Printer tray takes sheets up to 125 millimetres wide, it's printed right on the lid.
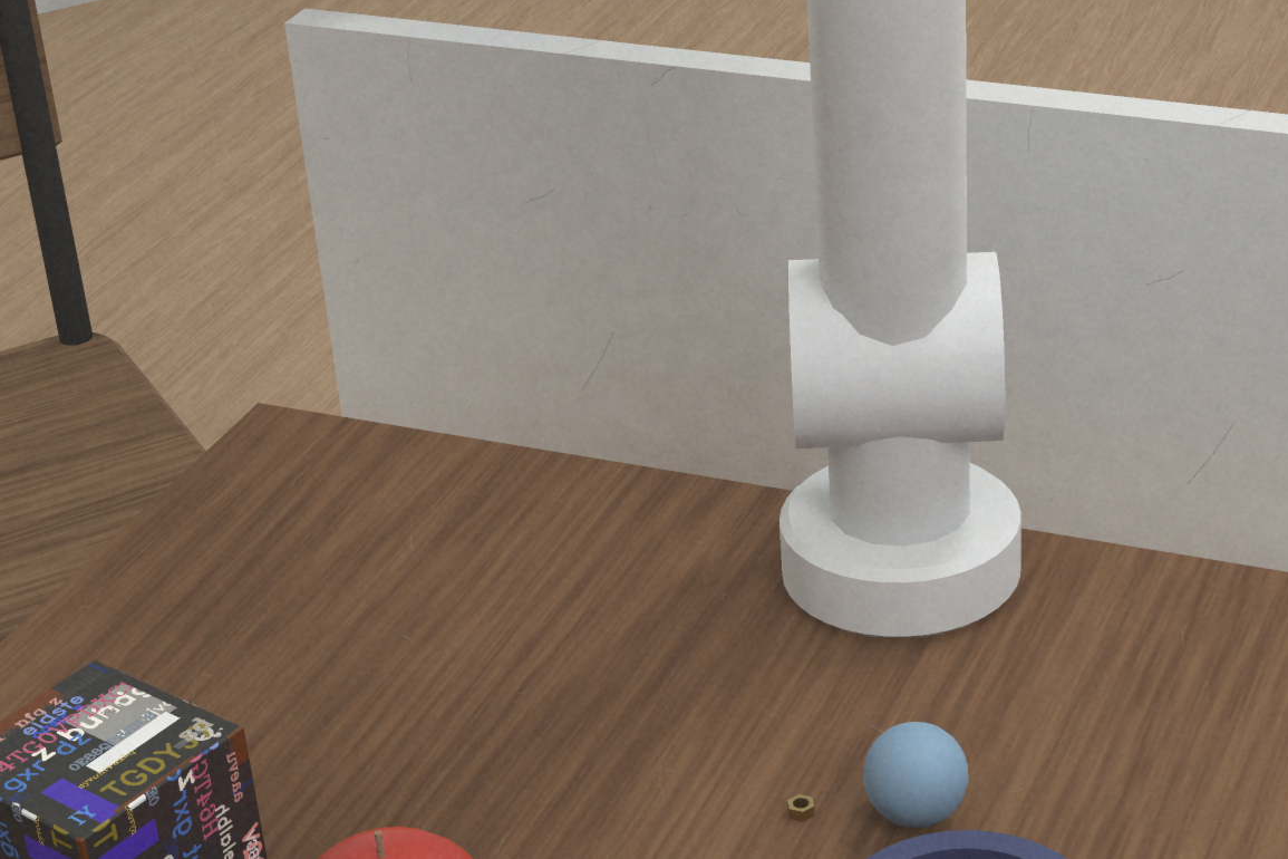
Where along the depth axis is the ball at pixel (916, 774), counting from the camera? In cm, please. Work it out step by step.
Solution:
Physical span ≈ 3.9 cm
Opposite edges: (863, 774), (967, 774)
Span in pixels = 967 − 863 = 104 px
Focal length ≈ 2720 px
Distance = focal length × physical span / span in pixels = 2720 × 3.9 / 104 = 102.0 cm
